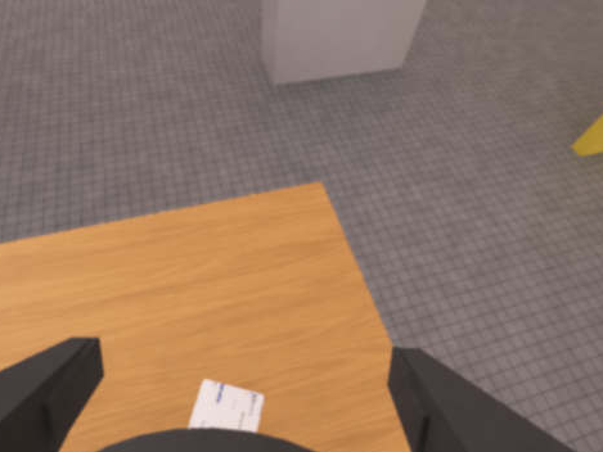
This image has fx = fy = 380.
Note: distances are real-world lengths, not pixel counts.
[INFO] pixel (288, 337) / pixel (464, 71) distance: 163.5 cm
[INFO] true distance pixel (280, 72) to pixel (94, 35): 82.2 cm
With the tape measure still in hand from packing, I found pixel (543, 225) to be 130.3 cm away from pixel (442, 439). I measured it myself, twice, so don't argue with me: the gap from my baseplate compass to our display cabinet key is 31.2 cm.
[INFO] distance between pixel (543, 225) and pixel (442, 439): 130.3 cm
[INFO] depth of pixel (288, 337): 34.2 cm
